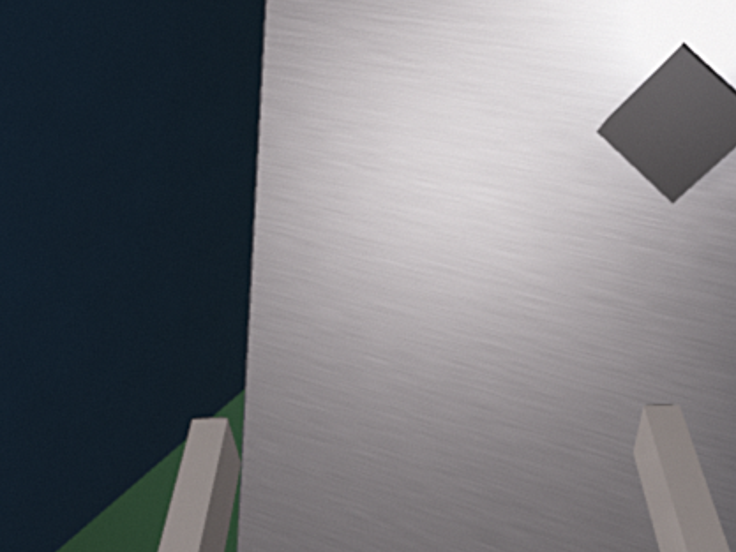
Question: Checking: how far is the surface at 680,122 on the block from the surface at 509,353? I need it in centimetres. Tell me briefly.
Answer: Around 13 cm.

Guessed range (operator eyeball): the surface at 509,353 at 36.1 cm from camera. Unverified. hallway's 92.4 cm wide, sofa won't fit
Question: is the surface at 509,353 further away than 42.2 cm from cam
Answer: No.

